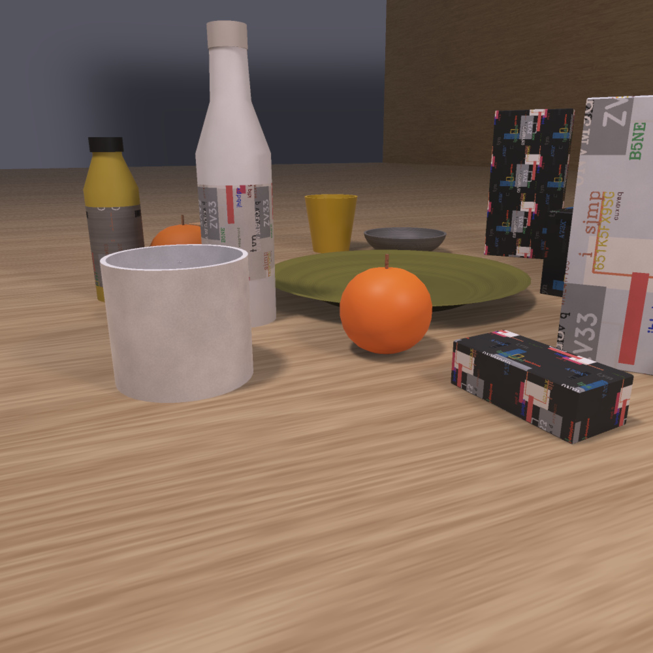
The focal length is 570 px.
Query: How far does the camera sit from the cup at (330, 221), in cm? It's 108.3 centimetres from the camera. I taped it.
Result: 108.3
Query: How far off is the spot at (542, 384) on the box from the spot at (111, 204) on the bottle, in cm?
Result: 57.2
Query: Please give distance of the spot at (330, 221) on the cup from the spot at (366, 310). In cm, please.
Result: 58.4
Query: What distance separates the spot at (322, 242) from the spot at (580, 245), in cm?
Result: 64.5
